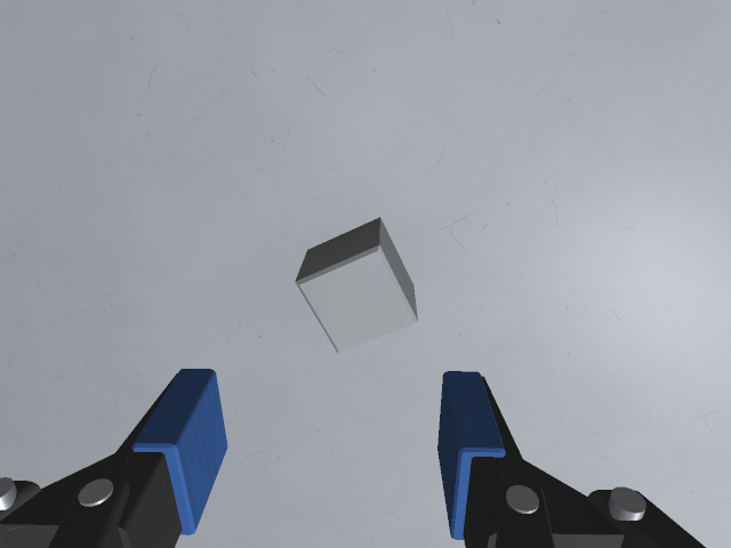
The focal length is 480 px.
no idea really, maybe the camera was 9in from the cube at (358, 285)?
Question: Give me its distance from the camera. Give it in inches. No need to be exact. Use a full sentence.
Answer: The distance from the camera to the cube at (358, 285) is 8in.

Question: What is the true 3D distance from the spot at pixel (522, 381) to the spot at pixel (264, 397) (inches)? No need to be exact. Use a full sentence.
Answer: Measured point to point, the spot at pixel (522, 381) and the spot at pixel (264, 397) are 6in apart.

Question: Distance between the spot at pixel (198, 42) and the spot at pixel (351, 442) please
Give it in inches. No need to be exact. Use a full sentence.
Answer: The Euclidean distance from the spot at pixel (198, 42) to the spot at pixel (351, 442) measures 9in.

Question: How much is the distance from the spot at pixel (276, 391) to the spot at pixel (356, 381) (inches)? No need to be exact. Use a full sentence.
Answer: The vector from the spot at pixel (276, 391) to the spot at pixel (356, 381) has a length of 2in.

